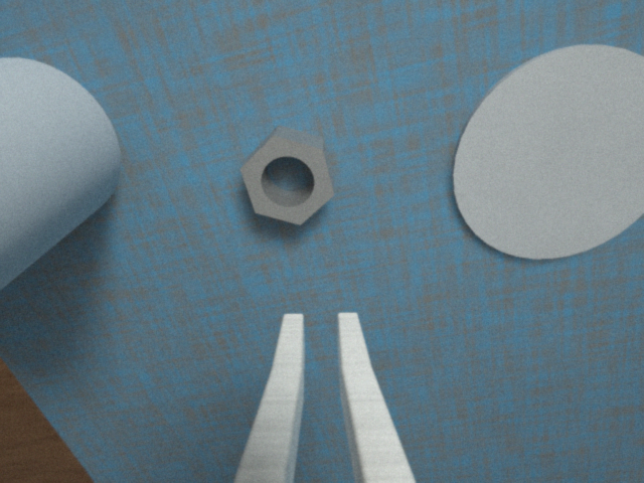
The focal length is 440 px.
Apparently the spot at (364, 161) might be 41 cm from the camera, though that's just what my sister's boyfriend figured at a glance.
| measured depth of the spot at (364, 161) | 22 cm |
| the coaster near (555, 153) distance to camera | 21 cm |
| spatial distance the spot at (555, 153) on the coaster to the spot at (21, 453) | 157 cm |
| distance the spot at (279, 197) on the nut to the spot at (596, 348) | 21 cm |
